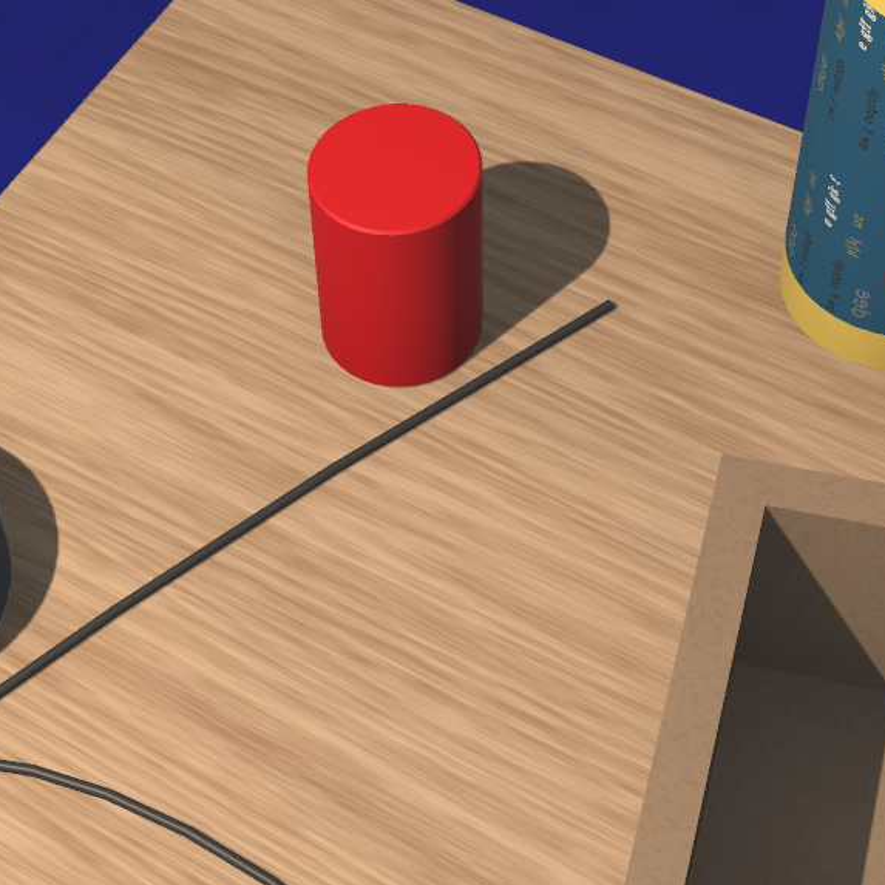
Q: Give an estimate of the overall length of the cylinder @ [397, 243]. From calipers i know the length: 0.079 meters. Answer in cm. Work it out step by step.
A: True span = 7.9 cm (your figure)
So the length is 7.9 cm.
